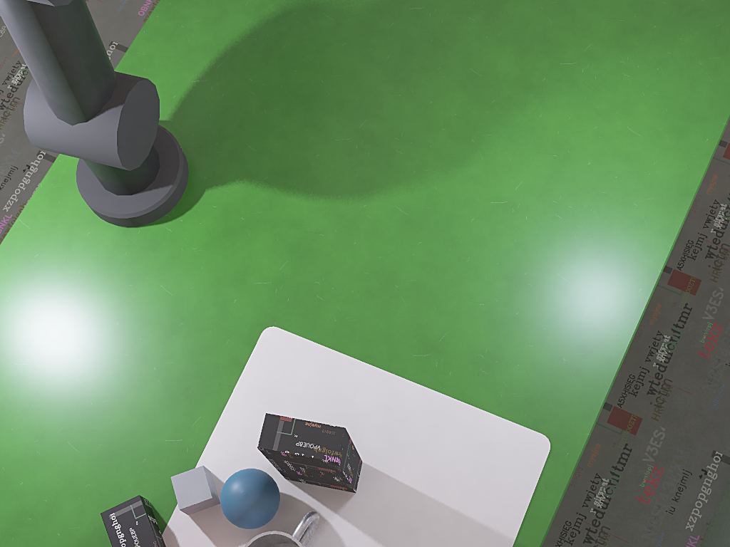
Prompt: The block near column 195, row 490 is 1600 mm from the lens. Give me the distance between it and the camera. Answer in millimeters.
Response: 1600 mm

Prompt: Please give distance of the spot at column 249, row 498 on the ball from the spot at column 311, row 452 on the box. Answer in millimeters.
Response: 184 mm

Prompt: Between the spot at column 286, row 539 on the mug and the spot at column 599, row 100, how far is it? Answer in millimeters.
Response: 902 mm

